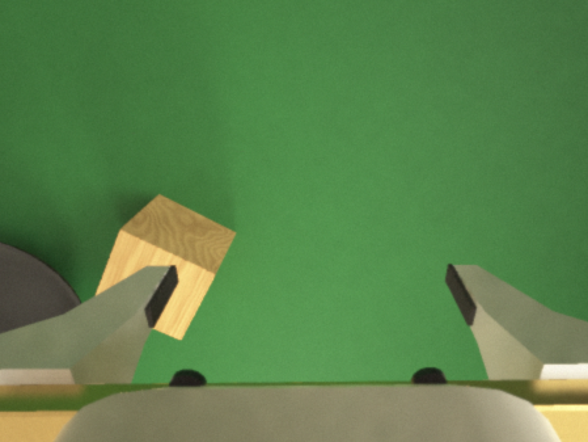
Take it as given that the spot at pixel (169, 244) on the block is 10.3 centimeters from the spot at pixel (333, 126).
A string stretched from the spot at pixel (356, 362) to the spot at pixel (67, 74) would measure 24.3 centimeters.
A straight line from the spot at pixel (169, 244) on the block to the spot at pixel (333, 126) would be 10.3 centimeters long.
